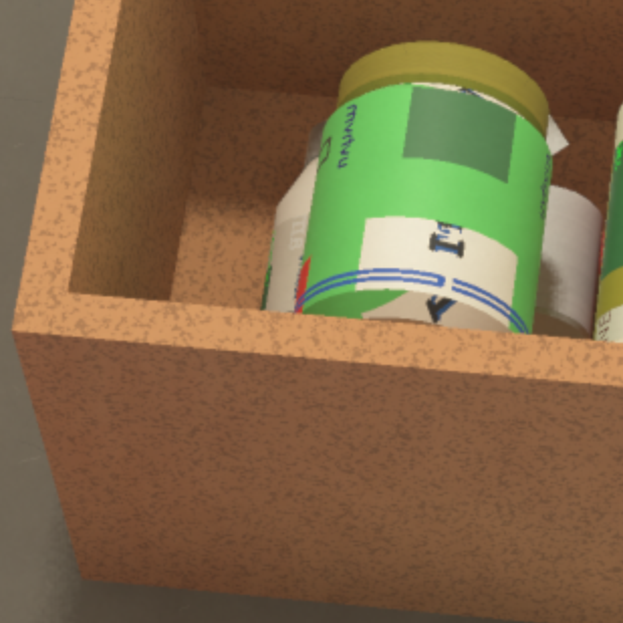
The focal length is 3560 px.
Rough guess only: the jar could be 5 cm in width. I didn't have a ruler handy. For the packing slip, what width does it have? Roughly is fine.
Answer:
7 cm.
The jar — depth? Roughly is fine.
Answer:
104 cm.
